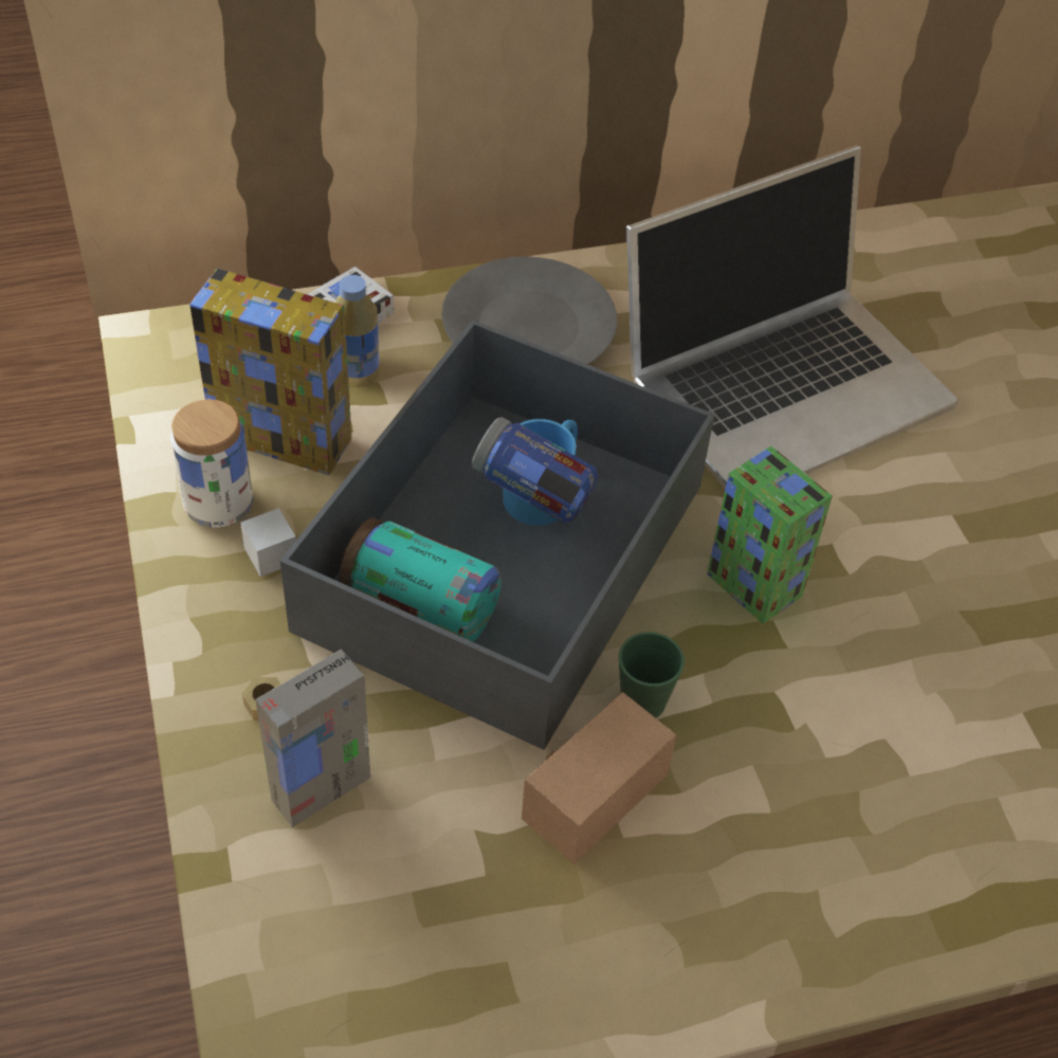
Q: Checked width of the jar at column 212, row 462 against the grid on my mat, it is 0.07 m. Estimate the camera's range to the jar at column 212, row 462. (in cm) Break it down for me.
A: Real size = 7.0 cm (your figure)
Endpoints: (176, 468), (247, 458)
Apparent size = sqrt((247 - 176)**2 + (468 - 458)**2) = 72 px
Focal length ~ 1570 px
Distance from the camera = focal length * real size / apparent size = 1570 * 7.0 / 72 = 152.6 cm
